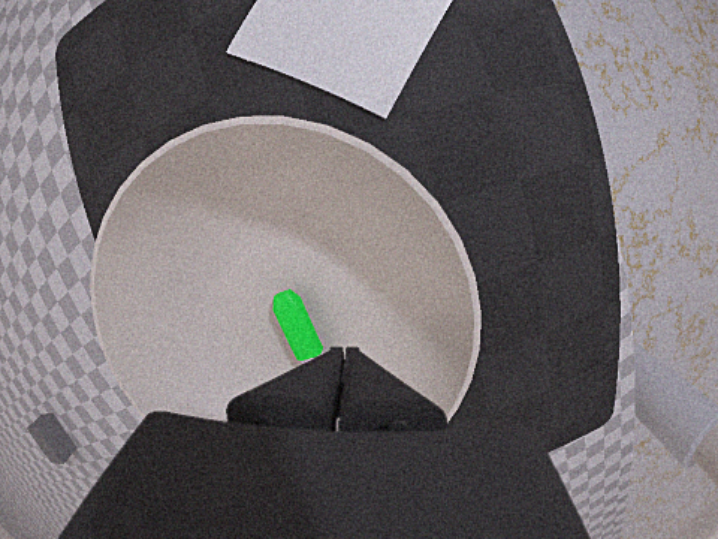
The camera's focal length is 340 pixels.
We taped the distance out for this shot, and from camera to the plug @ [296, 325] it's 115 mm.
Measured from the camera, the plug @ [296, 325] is 115 mm away.
